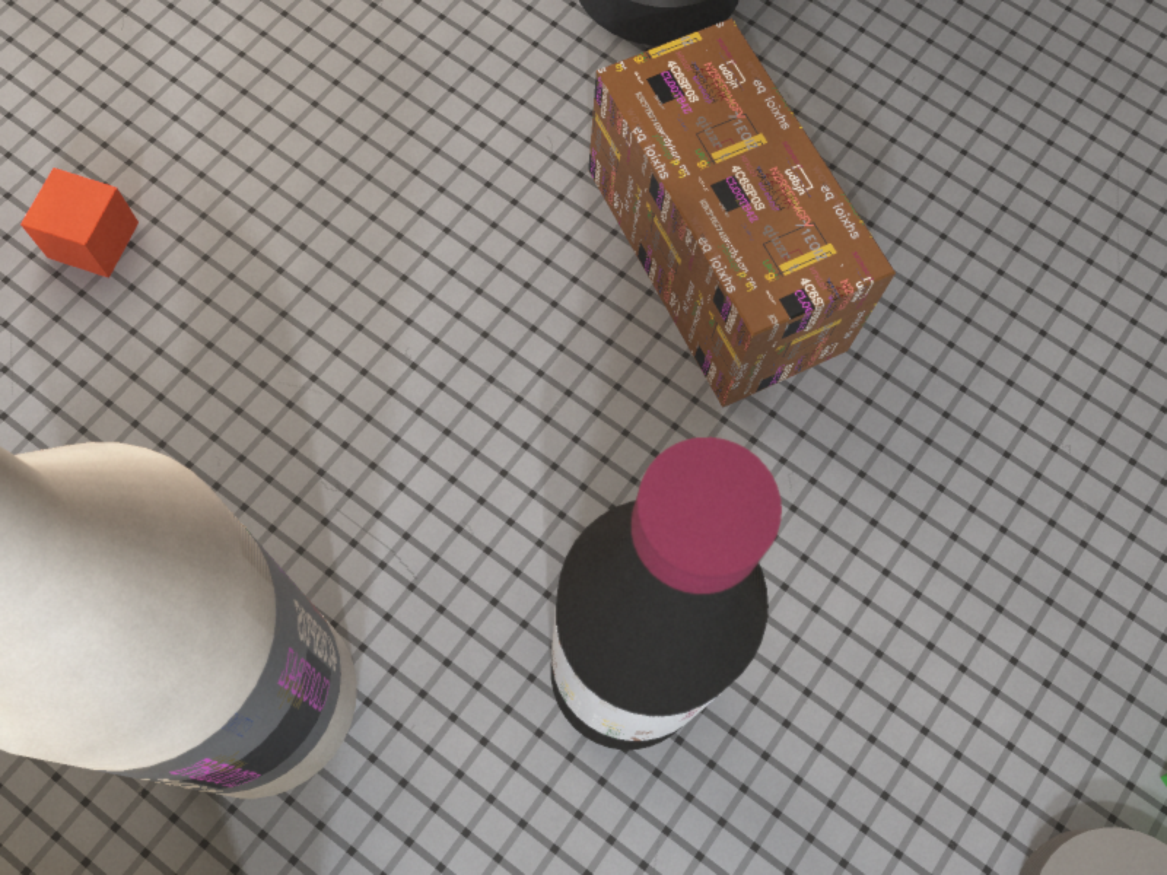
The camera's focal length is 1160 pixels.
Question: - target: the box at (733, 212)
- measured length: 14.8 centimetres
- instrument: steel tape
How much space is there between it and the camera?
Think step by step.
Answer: Actual size = 14.8 cm (as stated)
Edge pixels: (645, 51), (821, 362)
Size in the image = sqrt((821 - 645)**2 + (362 - 51)**2) = 357 px
Depth = focal length * actual size / size in the image = 1160 * 14.8 / 357 = 48.1 cm
